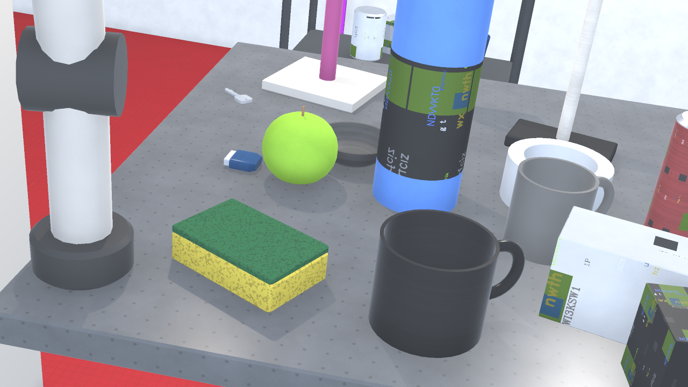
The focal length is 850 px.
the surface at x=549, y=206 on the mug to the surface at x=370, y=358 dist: 23 cm
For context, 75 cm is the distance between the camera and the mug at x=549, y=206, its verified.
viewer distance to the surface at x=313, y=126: 83 cm
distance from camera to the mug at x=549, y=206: 75 cm
